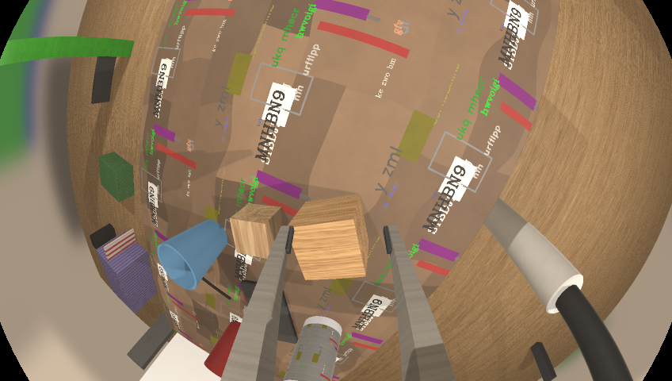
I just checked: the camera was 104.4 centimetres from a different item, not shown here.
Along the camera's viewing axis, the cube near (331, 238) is 18.5 centimetres out.
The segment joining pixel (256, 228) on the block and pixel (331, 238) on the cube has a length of 8.3 centimetres.
